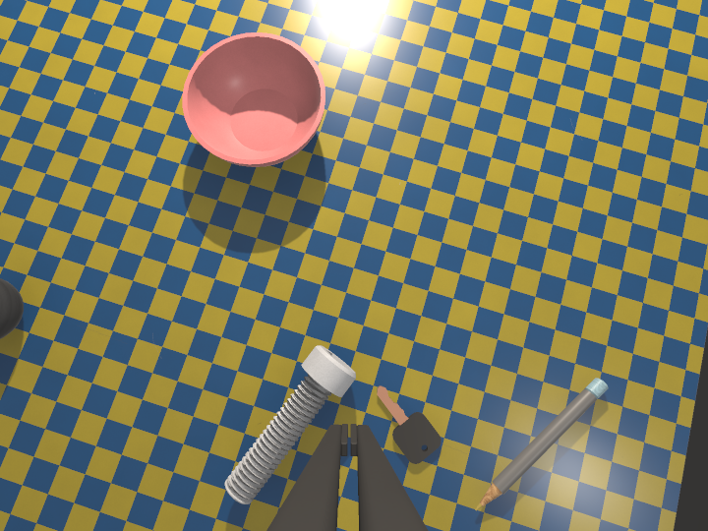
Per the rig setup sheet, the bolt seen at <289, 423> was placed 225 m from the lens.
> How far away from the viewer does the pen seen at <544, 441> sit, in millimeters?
The depth is 238 mm.
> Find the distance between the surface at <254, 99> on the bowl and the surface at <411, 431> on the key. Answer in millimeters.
That's roughly 246 mm.
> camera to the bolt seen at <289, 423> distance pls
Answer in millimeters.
It looks closer to 225 mm, so I'd double-check that 225 m.
